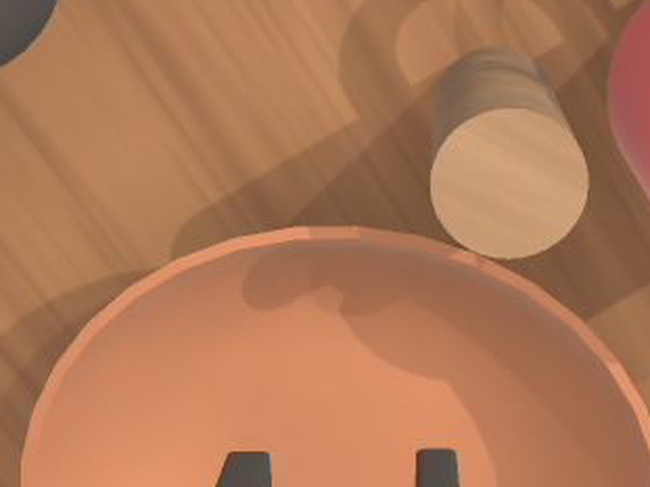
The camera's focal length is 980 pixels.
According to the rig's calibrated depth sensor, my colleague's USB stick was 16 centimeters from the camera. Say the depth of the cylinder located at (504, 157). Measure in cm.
19
